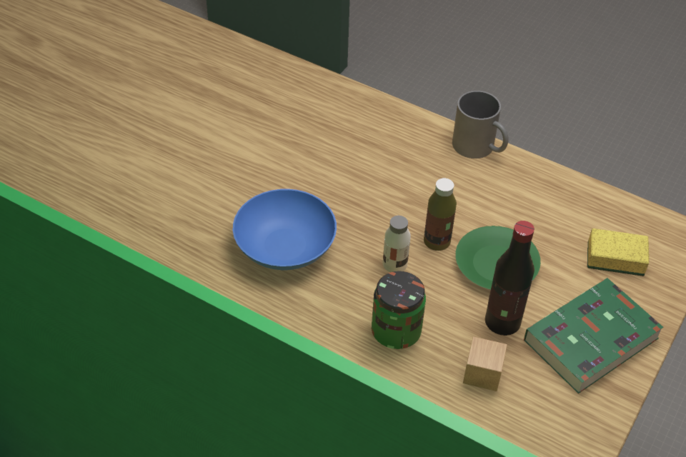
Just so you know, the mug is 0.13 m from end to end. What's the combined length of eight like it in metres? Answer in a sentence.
It works out to 1.04 m.
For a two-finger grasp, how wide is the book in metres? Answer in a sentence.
The physical width of the book comes out to 0.14 m.
